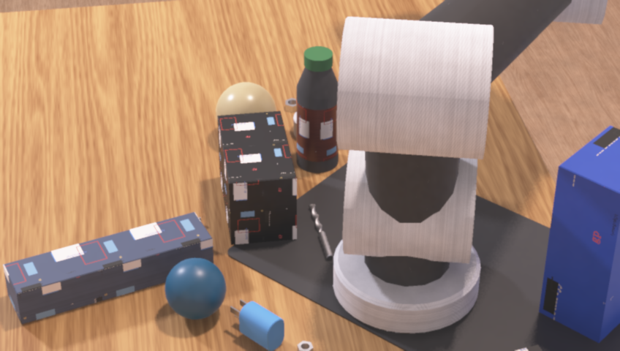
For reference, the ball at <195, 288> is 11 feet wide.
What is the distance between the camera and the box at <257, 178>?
Depth: 4.3 feet.
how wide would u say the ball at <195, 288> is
I think there's been a mix-up: it looks like 0.2 feet, not 11 feet.
